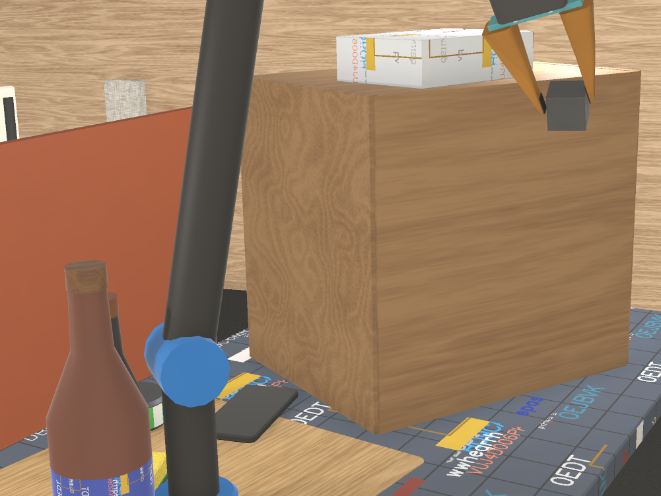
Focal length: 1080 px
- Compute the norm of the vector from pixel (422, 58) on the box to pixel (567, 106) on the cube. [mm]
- I'd say 186 millimetres.
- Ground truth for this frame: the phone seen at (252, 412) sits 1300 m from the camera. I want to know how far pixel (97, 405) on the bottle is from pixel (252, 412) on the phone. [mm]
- approx 491 millimetres
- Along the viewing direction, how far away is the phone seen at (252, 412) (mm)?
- About 1257 millimetres, going by the photo. Is 1300 m a typo?
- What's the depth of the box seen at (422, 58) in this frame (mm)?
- 1161 millimetres from the camera.
